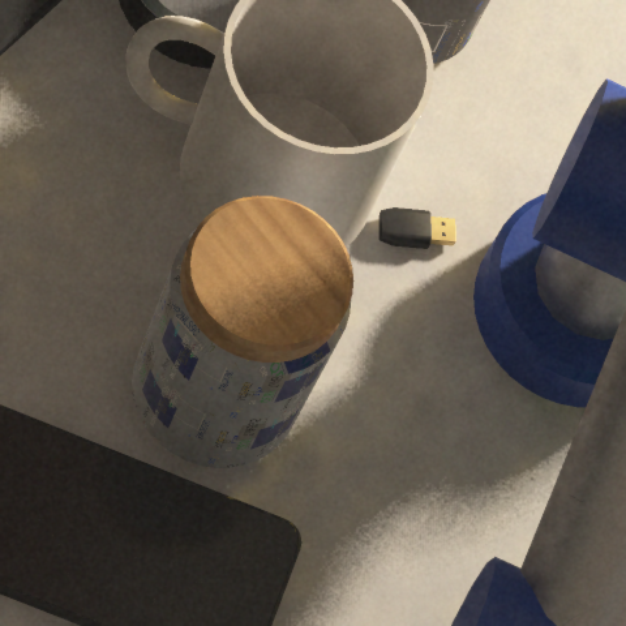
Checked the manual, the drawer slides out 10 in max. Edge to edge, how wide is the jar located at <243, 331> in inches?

about 2.8 in

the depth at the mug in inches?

about 49.3 in

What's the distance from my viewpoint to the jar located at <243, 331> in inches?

about 41.8 in

